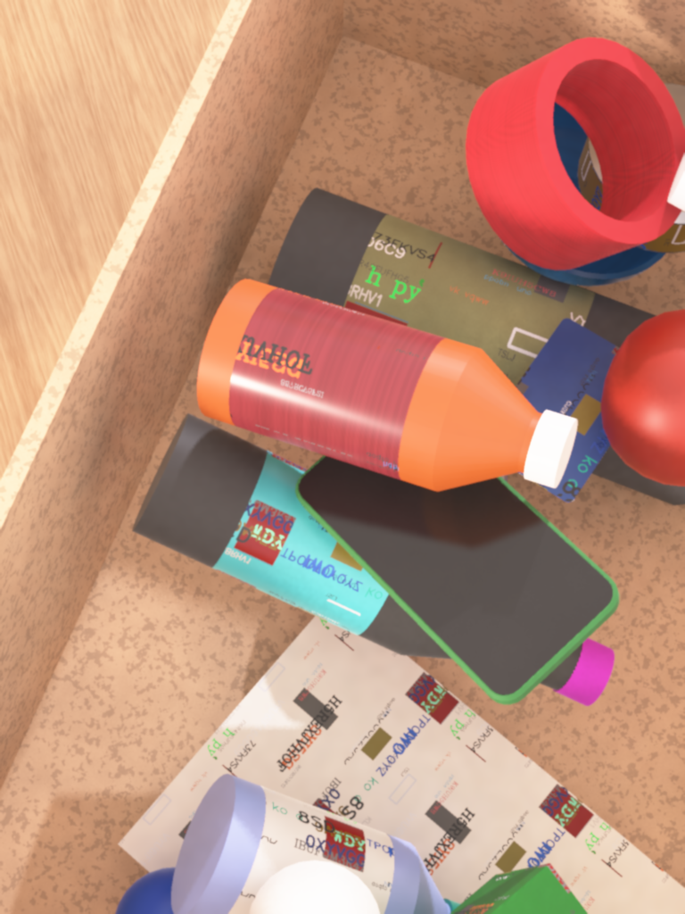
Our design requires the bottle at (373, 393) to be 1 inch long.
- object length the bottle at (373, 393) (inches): 6
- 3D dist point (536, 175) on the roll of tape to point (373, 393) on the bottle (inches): 5
